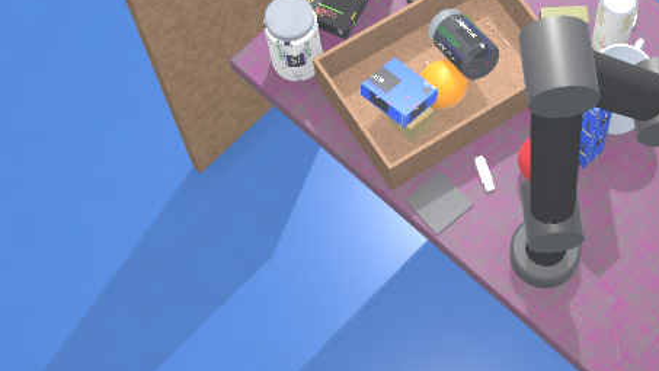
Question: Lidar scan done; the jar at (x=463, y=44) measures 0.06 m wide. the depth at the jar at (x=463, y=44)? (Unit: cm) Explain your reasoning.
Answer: Real size = 6.0 cm (your figure)
Endpoints: (448, 58), (478, 28)
Apparent size = √((478 − 448)² + (58 − 28)²) = 42 px
Focal length ≈ 1400 px
Depth = focal length × real size ÷ apparent size = 1400 × 6.0 ÷ 42 = 200.0 cm
